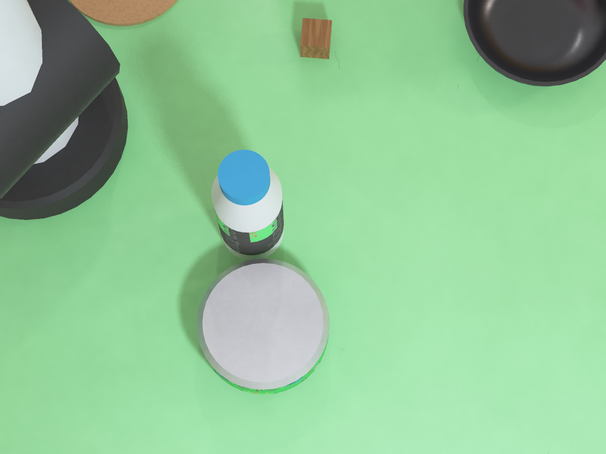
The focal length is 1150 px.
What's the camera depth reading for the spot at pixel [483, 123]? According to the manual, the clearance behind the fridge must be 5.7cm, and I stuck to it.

I'd say 80.2cm.

